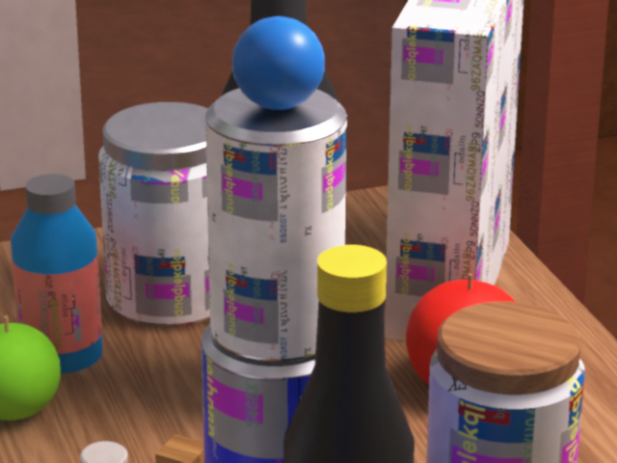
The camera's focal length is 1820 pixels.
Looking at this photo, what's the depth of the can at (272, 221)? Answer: roughly 841 millimeters
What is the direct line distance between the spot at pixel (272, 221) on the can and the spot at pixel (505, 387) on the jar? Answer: roughly 164 millimeters
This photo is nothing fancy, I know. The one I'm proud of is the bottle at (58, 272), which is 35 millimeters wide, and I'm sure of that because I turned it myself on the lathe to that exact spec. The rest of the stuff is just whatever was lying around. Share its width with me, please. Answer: 35 millimeters
